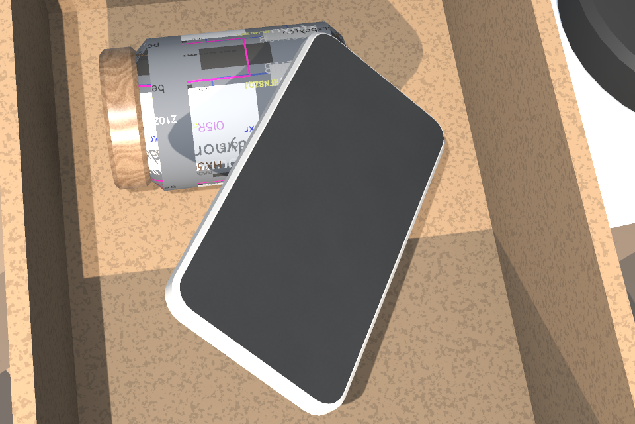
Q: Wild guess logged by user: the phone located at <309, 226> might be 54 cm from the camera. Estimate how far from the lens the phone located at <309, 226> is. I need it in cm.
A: Approximately 41.8 cm.
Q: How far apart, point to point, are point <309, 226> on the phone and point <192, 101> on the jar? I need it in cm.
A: Approximately 8.4 cm.
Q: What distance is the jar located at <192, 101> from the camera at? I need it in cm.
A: Approximately 46.7 cm.
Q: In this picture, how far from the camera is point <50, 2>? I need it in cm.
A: Approximately 54.2 cm.
